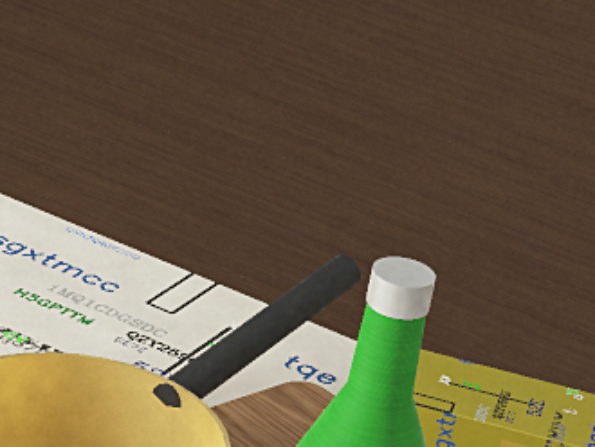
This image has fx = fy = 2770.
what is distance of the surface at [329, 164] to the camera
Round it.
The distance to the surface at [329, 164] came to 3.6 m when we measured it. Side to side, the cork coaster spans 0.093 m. 3.6 m.
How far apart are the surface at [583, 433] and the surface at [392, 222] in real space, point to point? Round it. Approximately 1.9 m.
